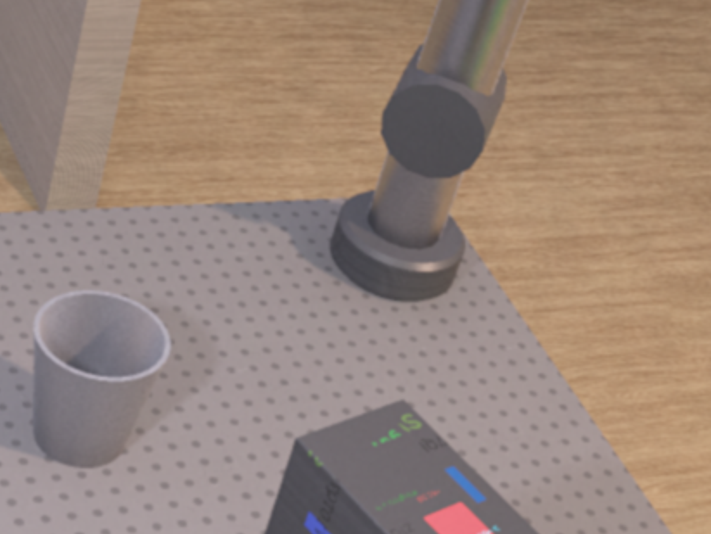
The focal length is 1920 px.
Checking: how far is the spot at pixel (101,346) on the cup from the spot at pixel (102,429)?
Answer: 2.5 inches
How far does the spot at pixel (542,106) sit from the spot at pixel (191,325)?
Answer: 81.1 inches
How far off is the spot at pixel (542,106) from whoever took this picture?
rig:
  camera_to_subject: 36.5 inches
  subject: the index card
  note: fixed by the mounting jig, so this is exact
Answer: 128.6 inches
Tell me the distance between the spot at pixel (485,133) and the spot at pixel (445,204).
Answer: 3.2 inches
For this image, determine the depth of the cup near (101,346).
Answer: 45.8 inches
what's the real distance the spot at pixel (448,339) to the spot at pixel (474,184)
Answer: 66.8 inches
